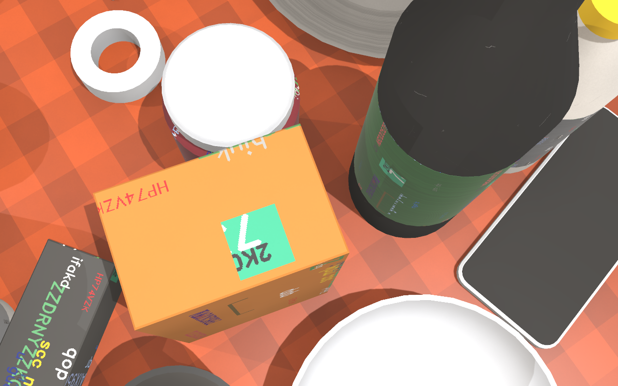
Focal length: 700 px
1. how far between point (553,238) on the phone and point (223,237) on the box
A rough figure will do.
It's about 25 centimetres.
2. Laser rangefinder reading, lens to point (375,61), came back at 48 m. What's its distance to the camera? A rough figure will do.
I think there's been a mix-up: it looks like 48 centimetres, not 48 m.
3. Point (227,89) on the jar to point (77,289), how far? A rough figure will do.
They're about 16 centimetres apart.
